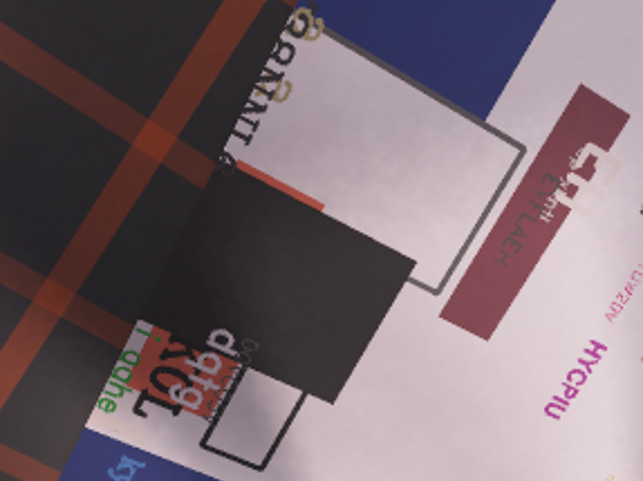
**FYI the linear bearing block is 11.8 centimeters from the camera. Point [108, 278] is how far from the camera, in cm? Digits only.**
13

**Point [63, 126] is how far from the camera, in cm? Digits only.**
12.4

